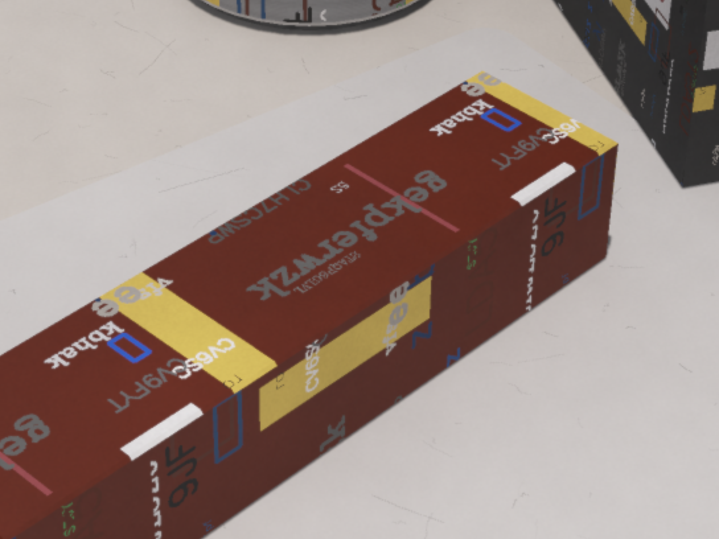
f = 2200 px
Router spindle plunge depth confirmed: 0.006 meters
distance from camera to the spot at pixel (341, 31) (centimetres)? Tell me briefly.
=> 62.2 centimeters.
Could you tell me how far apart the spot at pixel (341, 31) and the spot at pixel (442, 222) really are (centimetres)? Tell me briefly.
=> 14.2 centimeters or so.
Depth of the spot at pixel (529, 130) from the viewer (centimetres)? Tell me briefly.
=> It's about 52.2 centimeters away.
